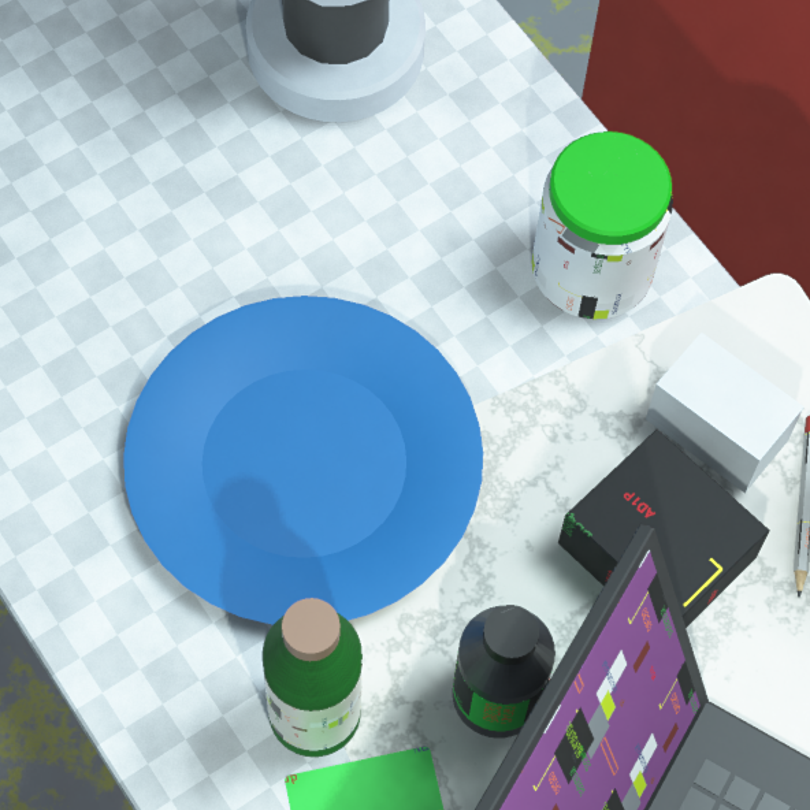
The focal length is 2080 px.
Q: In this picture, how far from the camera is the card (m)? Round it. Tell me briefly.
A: Approximately 1.2 meters.
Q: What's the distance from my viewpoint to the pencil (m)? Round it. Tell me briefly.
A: Estimated at 1.28 meters.
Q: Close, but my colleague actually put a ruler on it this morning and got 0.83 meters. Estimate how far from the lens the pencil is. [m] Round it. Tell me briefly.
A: 0.83 meters from the camera.
